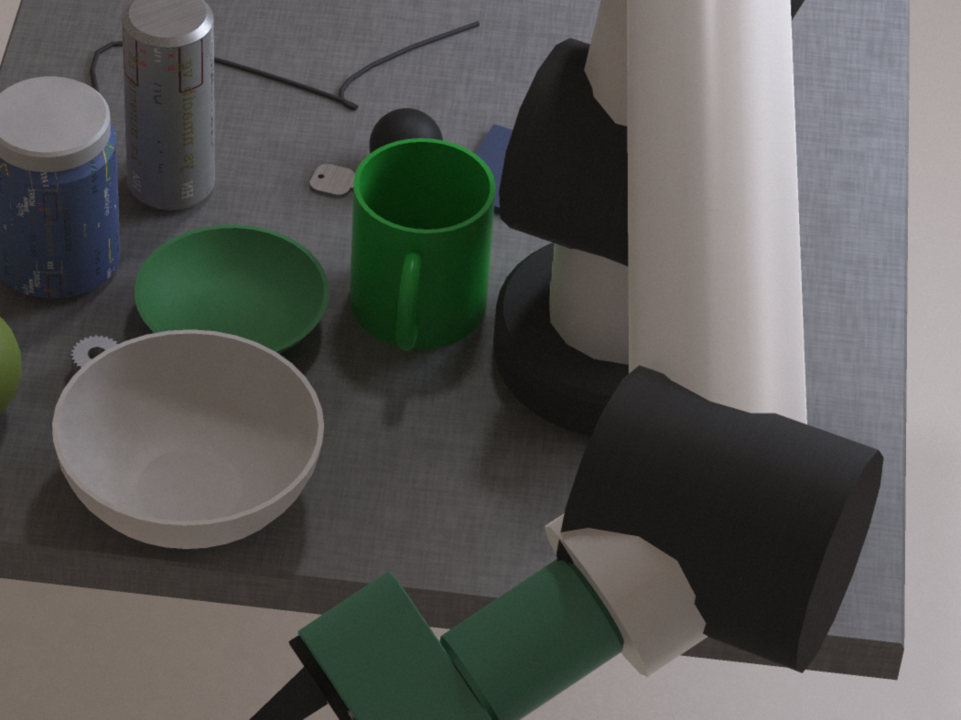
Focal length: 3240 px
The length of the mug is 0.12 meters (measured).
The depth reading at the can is 1.88 meters.
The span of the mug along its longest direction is 0.12 meters.
